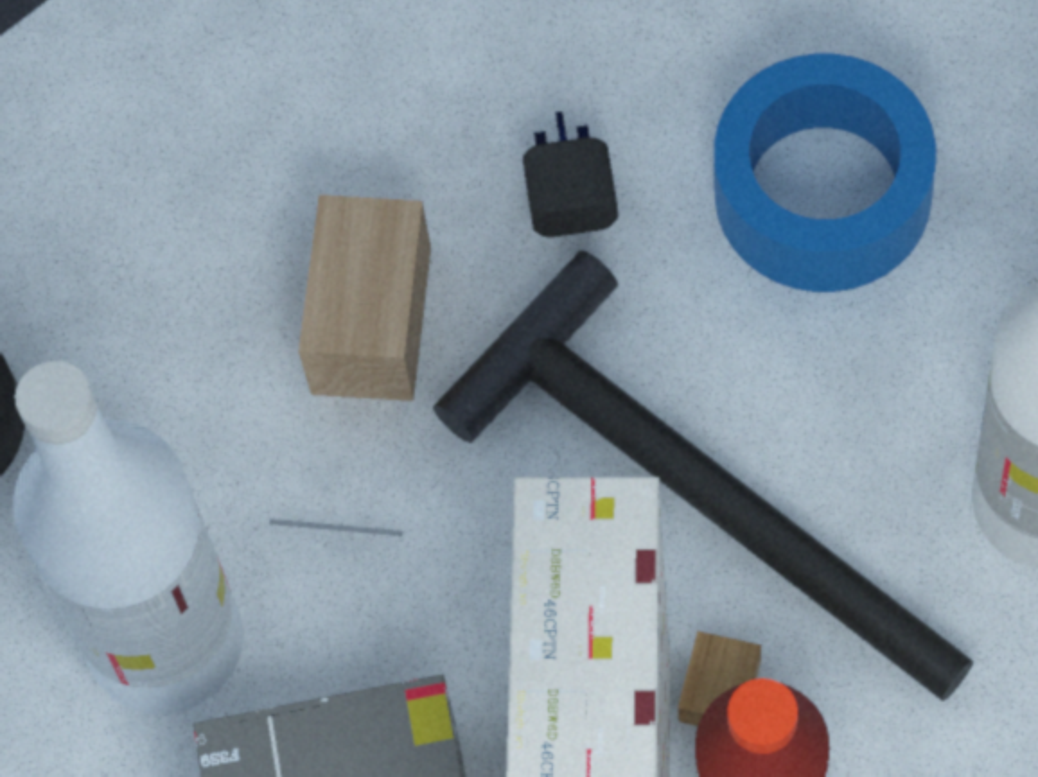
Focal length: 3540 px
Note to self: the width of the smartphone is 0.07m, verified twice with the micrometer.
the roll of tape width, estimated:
0.11m.
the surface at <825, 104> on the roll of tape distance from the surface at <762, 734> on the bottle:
0.4m.
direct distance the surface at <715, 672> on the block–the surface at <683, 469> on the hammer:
0.1m.
